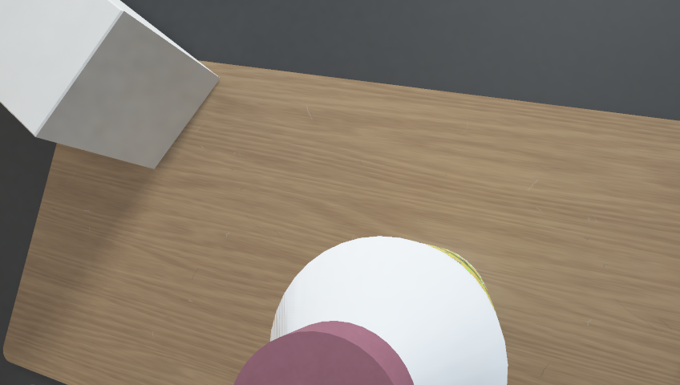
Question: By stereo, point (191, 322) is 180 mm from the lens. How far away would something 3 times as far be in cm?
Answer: Going by the figure you gave, it's 54 centimeters.

